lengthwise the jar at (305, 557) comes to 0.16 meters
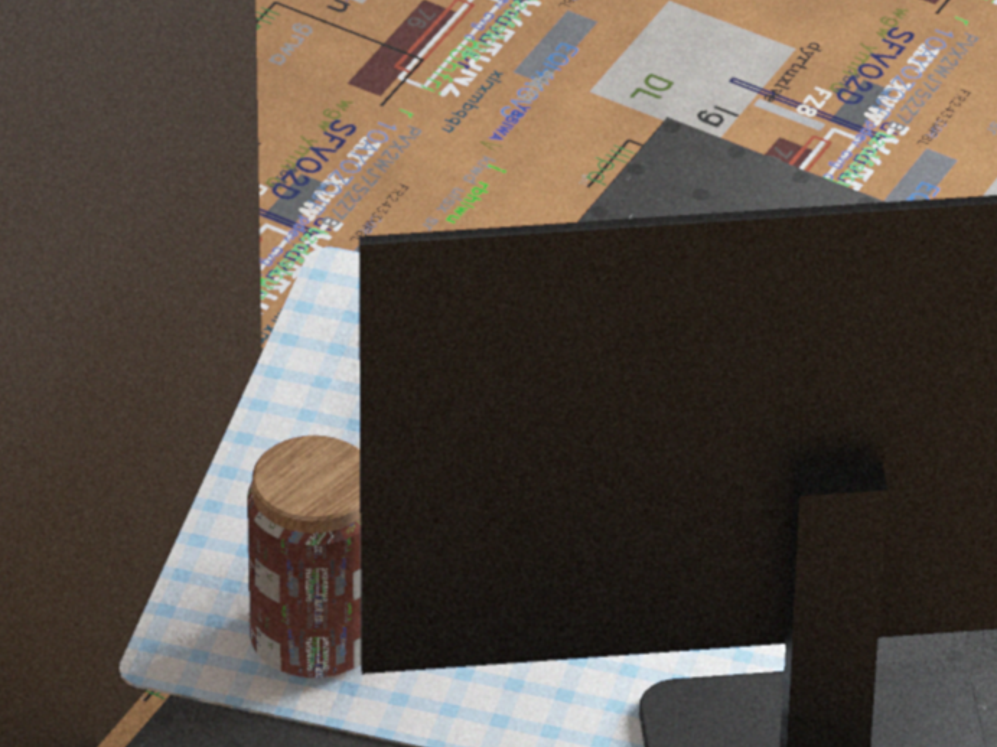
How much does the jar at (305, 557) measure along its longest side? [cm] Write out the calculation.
Actual size ≈ 16.0 cm (given)
So the length is 16.0 cm.
